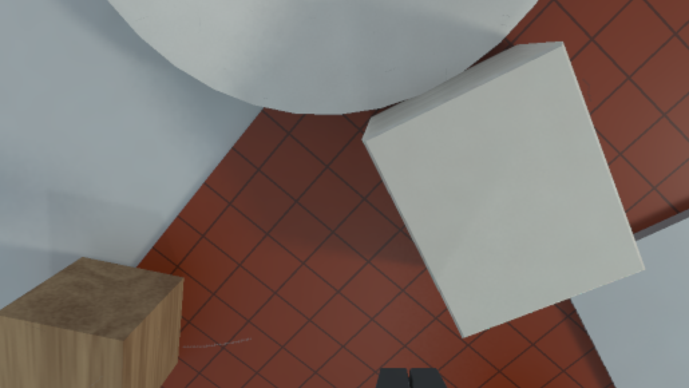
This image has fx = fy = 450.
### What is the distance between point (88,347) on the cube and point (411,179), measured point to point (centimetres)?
About 11.4 centimetres.

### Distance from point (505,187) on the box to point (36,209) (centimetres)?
I get 17.5 centimetres.

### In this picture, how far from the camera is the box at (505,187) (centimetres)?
Roughly 11.2 centimetres from the viewpoint.

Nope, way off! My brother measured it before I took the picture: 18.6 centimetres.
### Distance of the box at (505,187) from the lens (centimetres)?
The camera is 18.6 centimetres from the box at (505,187).

